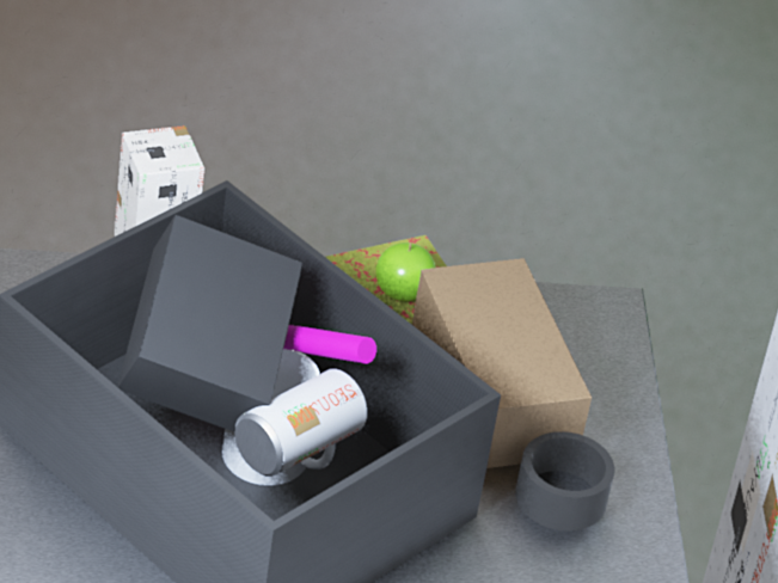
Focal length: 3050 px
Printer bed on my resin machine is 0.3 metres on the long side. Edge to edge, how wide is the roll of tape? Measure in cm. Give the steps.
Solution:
Distance from the camera ≈ 304.8 cm
Edge pixels: (520, 470), (608, 492)
Size in pixels = √((608 - 520)² + (492 - 470)²) = 91 px
Actual size = distance from the camera · size in pixels / focal length = 304.8 · 91 / 3050 = 9.1 cm
